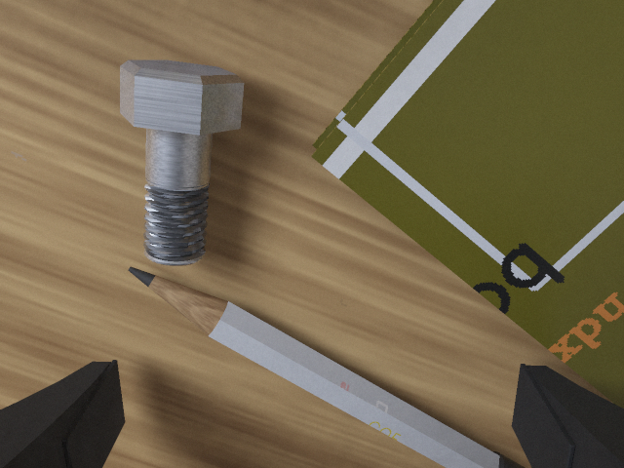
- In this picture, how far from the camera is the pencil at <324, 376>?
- Around 12 centimeters
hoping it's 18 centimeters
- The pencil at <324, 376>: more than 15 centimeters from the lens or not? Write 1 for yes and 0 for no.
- 0
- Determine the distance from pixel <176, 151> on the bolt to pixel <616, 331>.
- Around 9 centimeters
